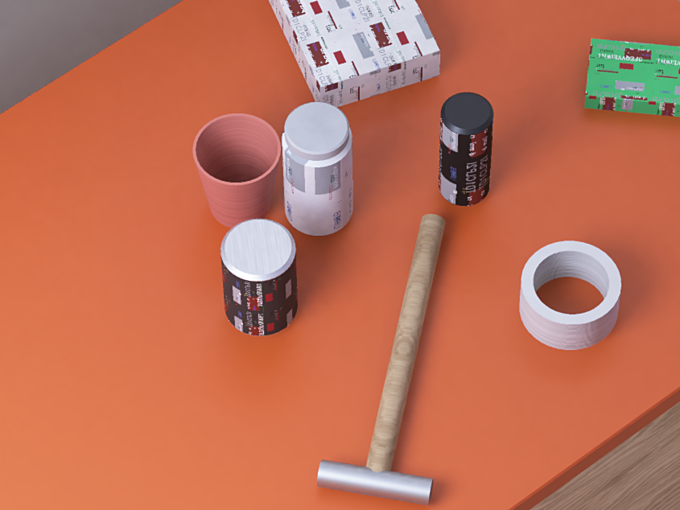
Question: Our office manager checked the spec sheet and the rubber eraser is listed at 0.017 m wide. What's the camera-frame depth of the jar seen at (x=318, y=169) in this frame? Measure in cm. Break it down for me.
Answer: Physical size: about 6.9 cm
Opposite edges: (284, 169), (352, 168)
Size in the image = sqrt((352 - 284)^2 + (169 - 168)^2) = 68 px
Focal length: about 3230 px
Depth = focal length * physical size / size in the image = 3230 * 6.9 / 68 = 327.8 cm
